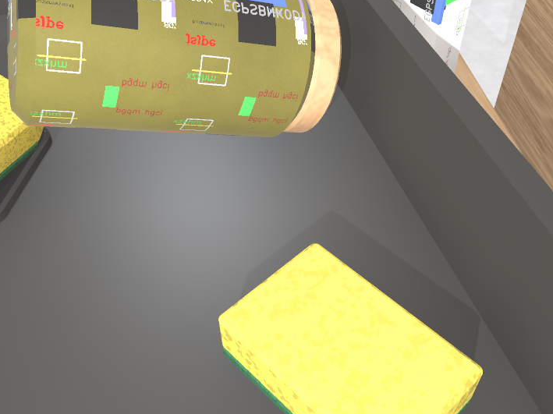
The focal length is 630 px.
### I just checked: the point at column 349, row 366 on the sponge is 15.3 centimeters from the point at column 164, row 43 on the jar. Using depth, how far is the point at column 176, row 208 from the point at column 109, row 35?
About 9.6 centimeters.

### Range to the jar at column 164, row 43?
About 27 centimeters.

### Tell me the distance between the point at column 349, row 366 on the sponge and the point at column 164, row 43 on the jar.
15.3 centimeters.

